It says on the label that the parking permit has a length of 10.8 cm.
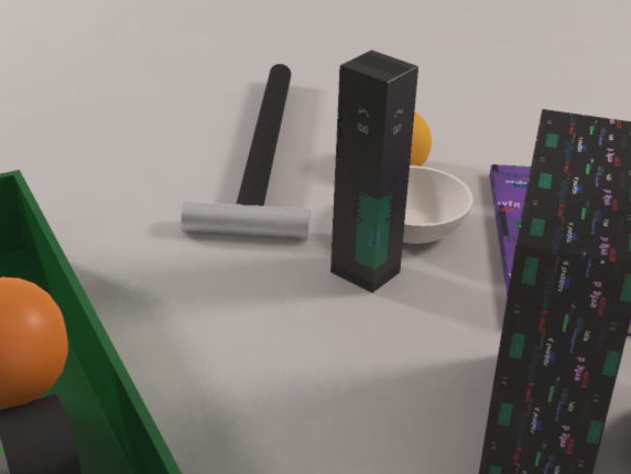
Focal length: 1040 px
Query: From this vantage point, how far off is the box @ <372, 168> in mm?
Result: 786 millimeters
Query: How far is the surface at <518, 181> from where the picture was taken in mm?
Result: 978 millimeters
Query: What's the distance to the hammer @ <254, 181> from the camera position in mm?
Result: 939 millimeters
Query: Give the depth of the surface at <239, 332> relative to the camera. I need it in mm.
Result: 799 millimeters
